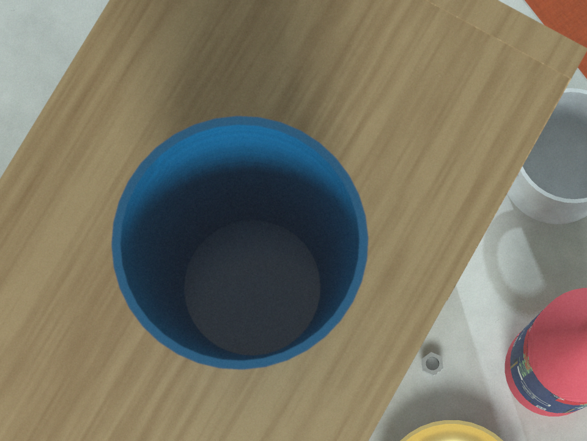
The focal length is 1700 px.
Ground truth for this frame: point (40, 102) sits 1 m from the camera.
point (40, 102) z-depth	1 m
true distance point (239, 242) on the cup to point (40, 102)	0.536 m
